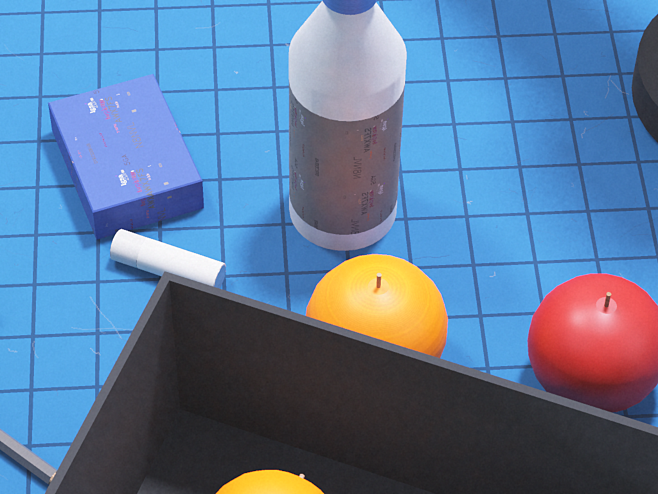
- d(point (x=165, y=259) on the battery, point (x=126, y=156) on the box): 7.3 cm
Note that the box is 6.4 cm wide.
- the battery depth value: 105.1 cm
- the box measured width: 6.4 cm
